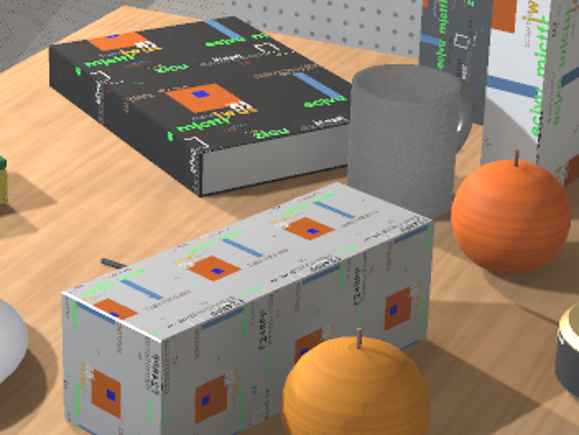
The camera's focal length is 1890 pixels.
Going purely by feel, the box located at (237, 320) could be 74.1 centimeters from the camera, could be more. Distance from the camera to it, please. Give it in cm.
approx. 91.6 centimeters
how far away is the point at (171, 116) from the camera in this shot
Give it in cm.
approx. 124.9 centimeters
